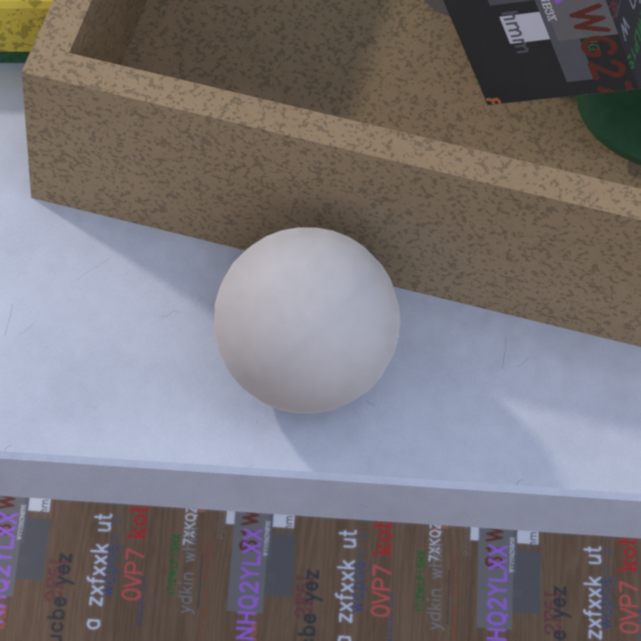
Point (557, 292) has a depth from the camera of 40.1 inches.
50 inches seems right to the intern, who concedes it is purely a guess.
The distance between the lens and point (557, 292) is 40.1 inches.
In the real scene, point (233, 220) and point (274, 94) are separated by 3 inches, point to point.
